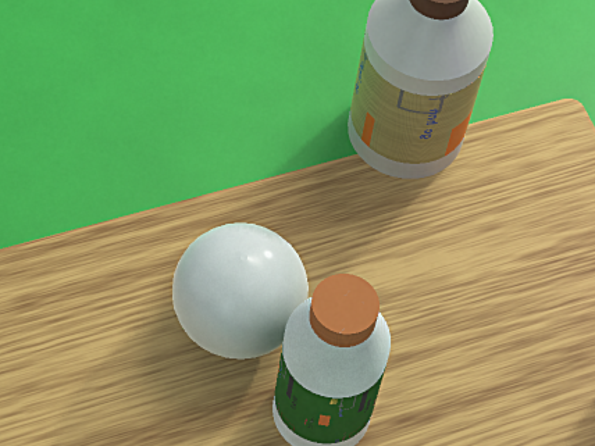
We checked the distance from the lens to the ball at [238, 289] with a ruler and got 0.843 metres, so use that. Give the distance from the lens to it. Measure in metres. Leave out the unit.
0.843
